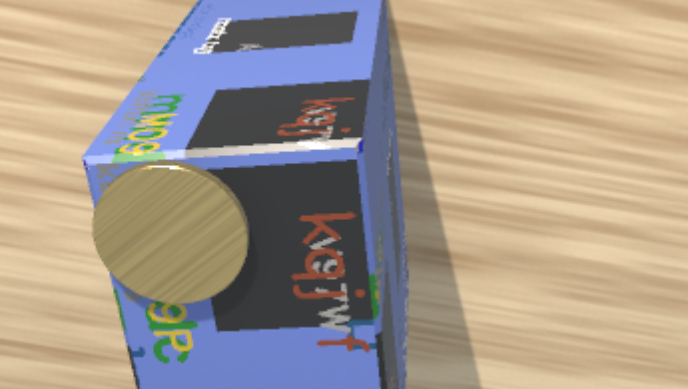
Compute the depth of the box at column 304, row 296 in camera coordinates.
13.2 centimeters
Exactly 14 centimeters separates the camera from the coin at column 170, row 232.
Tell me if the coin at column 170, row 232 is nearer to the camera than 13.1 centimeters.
no
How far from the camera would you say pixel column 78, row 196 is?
23.9 centimeters
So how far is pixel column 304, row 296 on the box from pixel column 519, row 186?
9.7 centimeters
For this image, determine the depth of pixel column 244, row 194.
13.9 centimeters
